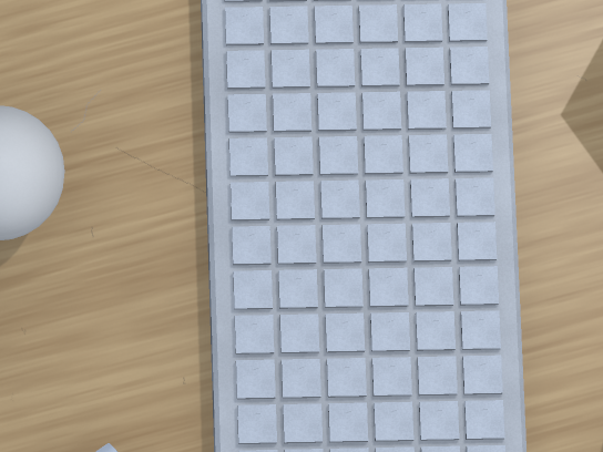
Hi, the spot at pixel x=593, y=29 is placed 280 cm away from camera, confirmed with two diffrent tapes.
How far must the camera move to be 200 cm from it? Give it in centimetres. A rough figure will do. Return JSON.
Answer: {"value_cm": 80}
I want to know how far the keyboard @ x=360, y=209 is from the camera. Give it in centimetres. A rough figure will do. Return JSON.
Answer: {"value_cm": 275}
